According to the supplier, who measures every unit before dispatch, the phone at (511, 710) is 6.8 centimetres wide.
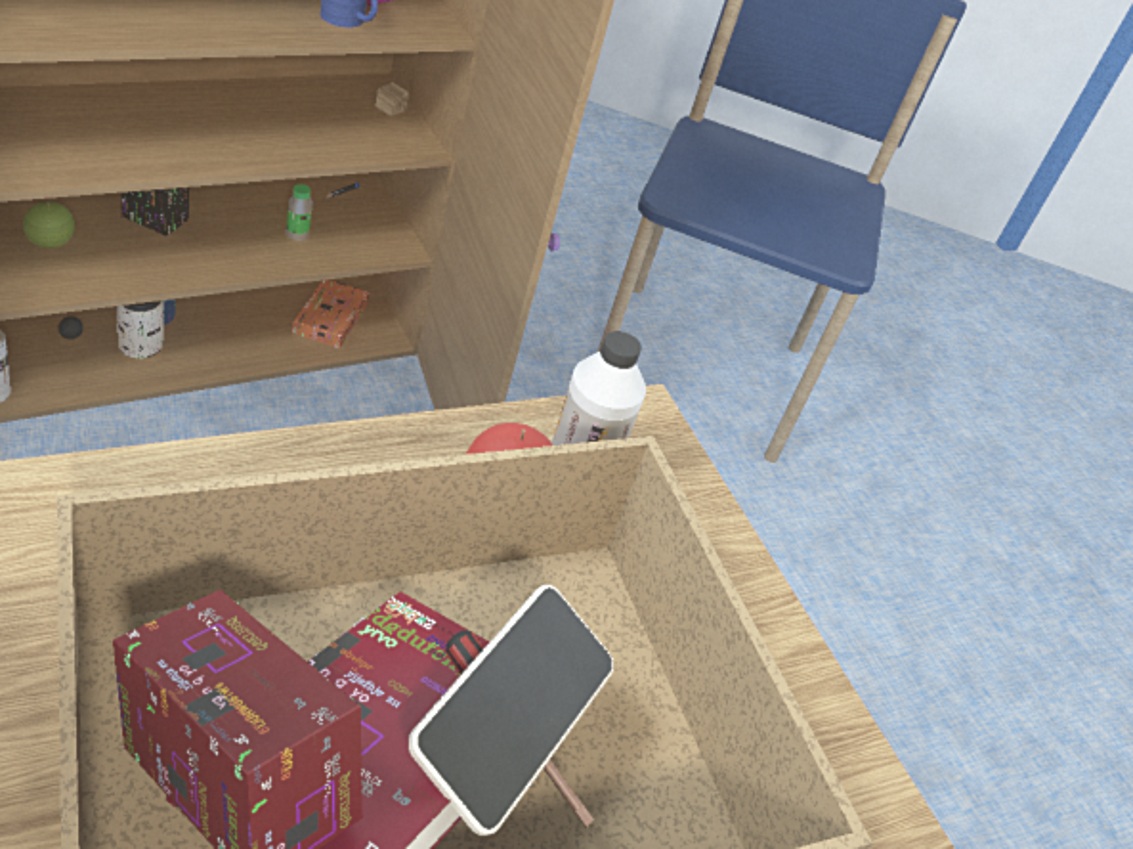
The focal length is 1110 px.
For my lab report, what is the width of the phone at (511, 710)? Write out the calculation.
Physical span ≈ 6.8 cm (from the question)
No estimate is needed, so the answer is 6.8 cm.
